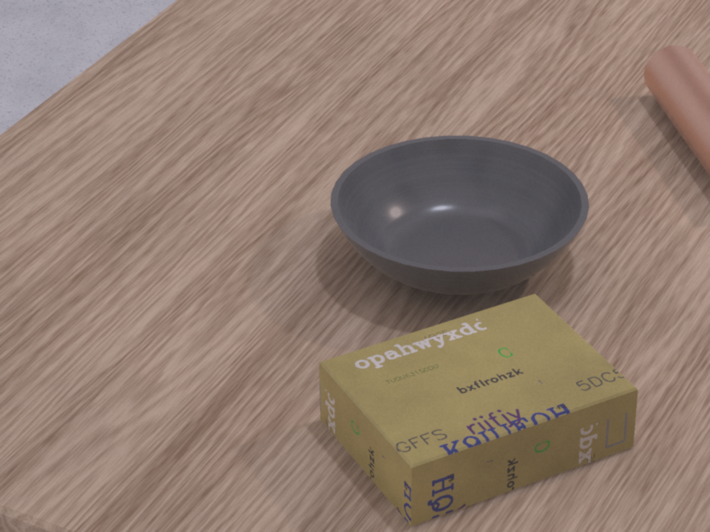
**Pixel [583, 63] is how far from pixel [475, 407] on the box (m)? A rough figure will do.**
0.32 meters

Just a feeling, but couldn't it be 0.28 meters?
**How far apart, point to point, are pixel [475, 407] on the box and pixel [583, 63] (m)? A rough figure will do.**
0.32 meters

